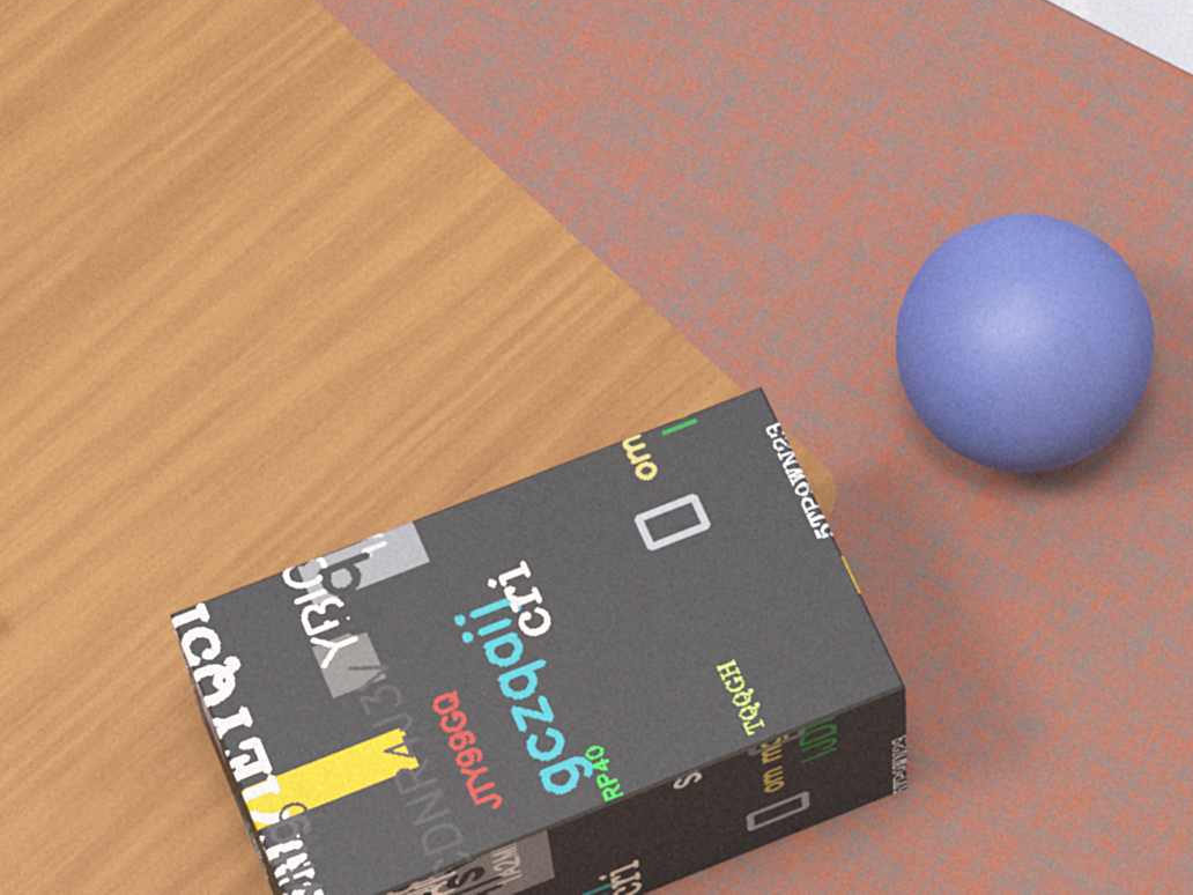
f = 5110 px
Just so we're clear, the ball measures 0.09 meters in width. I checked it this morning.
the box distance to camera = 1.7 meters.
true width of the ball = 0.09 meters.
